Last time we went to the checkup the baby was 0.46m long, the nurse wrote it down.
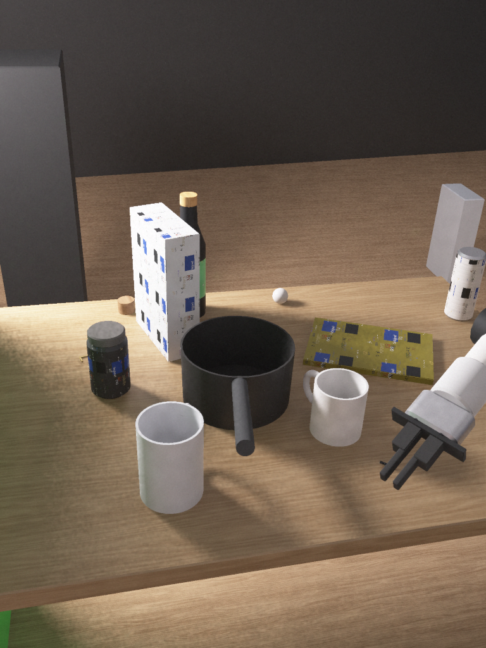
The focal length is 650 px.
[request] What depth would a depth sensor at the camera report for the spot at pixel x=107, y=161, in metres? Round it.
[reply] 4.27m.
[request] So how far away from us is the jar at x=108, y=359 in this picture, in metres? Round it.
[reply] 0.95m.
